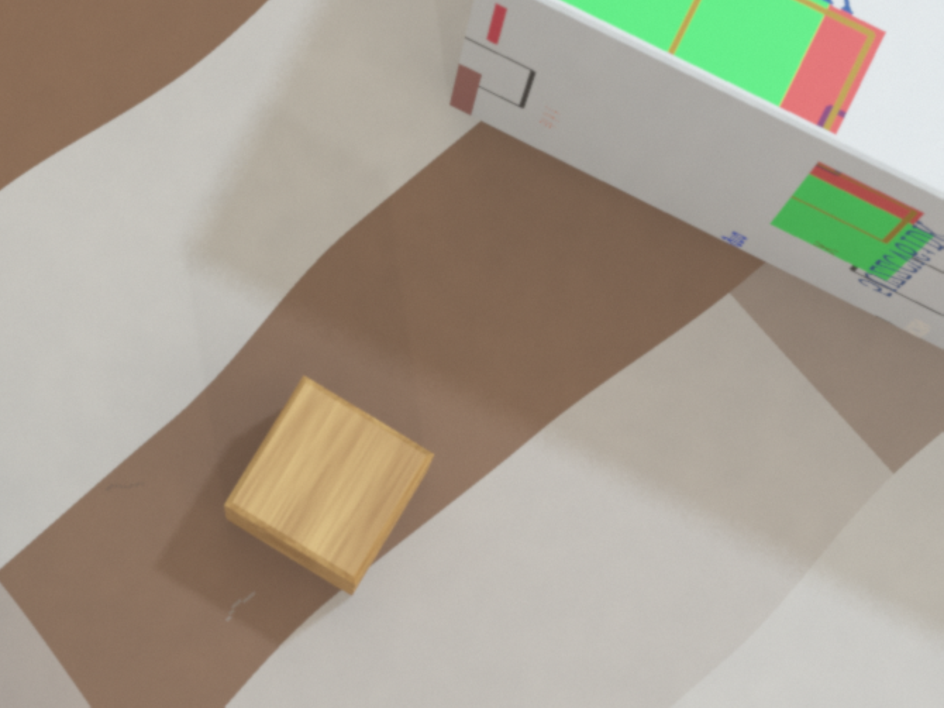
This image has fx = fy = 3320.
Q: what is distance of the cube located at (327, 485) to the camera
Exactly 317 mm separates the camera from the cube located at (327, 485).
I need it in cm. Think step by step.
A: Depth = 31.7 cm (your figure)
There's nothing to calculate: the depth is 31.7 cm.
